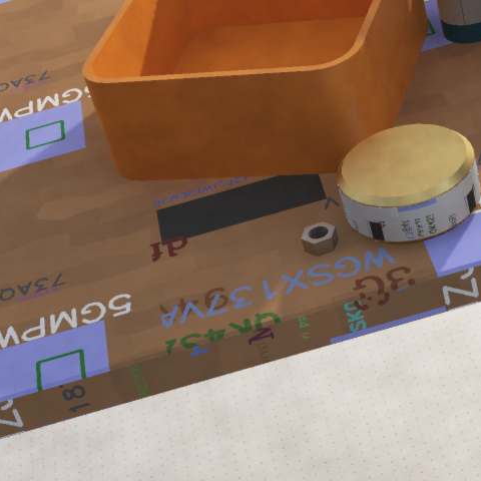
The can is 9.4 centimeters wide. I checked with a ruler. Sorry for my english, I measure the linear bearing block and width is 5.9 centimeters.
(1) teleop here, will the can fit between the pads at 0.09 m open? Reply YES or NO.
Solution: NO
